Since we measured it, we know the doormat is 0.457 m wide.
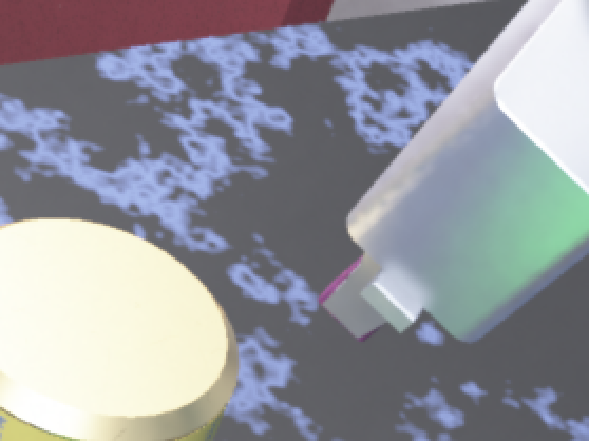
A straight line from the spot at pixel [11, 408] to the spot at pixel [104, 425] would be 0.019 m long.
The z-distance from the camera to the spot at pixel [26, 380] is 0.541 m.
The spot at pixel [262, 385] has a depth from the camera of 0.748 m.
